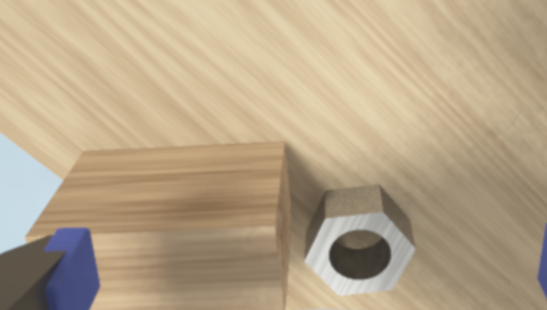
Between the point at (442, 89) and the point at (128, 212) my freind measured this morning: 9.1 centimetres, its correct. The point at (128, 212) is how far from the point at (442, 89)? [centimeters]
It comes to 9.1 centimetres.
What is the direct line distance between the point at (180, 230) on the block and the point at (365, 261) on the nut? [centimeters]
It comes to 7 centimetres.
